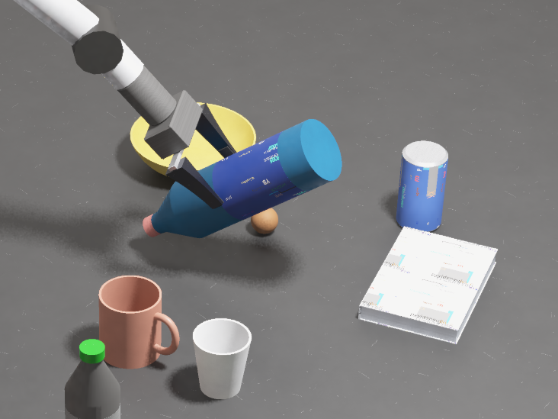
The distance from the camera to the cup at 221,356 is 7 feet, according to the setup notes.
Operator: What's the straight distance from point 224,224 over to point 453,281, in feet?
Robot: 1 foot
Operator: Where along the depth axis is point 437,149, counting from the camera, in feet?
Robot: 8 feet
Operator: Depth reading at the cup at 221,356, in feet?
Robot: 7 feet
